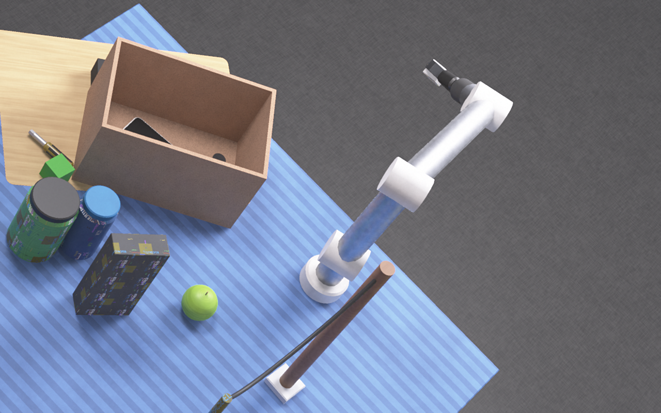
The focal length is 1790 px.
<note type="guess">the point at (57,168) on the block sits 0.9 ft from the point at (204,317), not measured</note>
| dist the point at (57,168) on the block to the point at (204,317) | 1.2 ft |
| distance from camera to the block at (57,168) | 10.1 ft |
